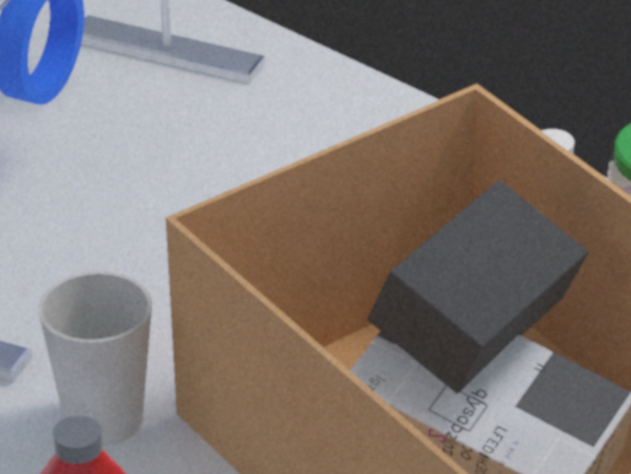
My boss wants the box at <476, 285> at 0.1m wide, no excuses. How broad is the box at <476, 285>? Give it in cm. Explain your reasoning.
Depth ≈ 195.0 cm
Edge pixels: (432, 236), (522, 335)
Size in the image = √((522 - 432)² + (335 - 236)²) = 134 px
Focal length ≈ 3000 px
Physical size = depth · size in the image / focal length = 195.0 · 134 / 3000 = 8.7 cm
